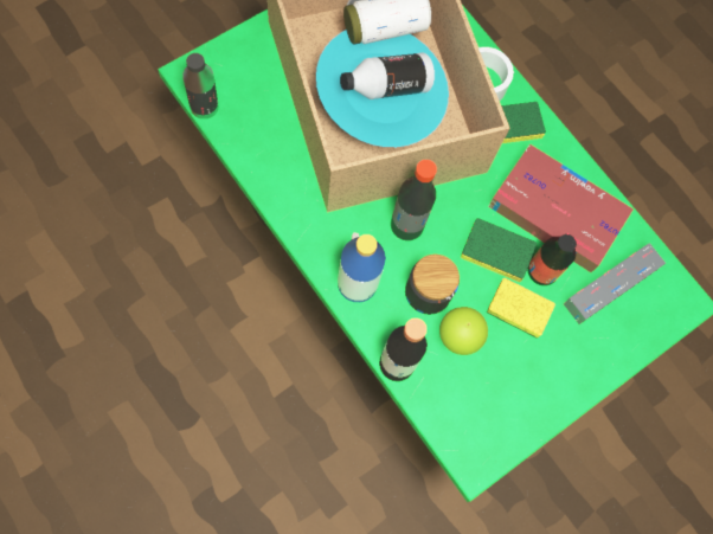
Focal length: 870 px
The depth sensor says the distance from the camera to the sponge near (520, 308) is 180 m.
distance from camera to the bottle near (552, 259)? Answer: 1.4 m.
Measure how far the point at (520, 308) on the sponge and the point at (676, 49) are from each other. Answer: 1.48 m.
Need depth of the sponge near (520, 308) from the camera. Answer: That 180 m doesn't fit this picture. I'd estimate 1.45 m.
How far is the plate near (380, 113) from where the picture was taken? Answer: 1.51 m.
